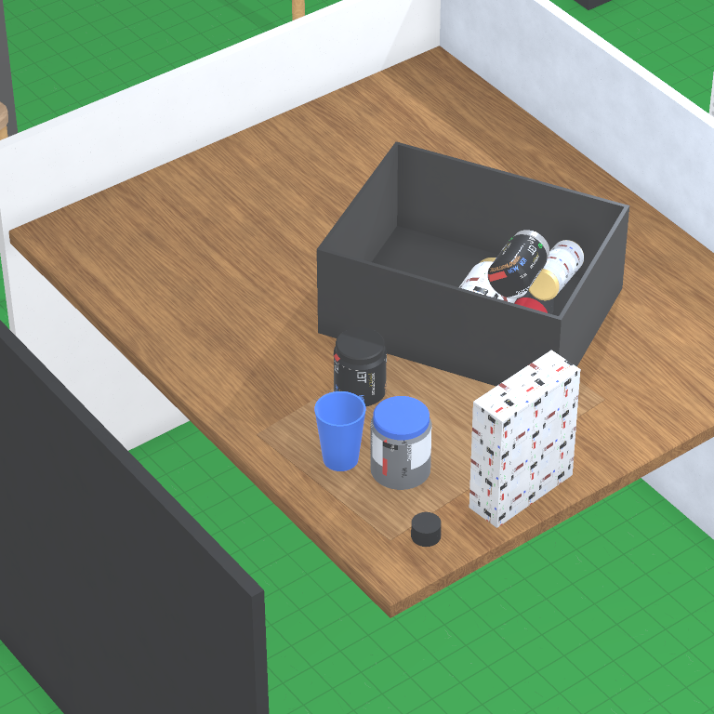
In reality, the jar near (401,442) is 0.09 metres wide.
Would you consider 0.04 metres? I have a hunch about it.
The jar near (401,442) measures 0.09 metres across.
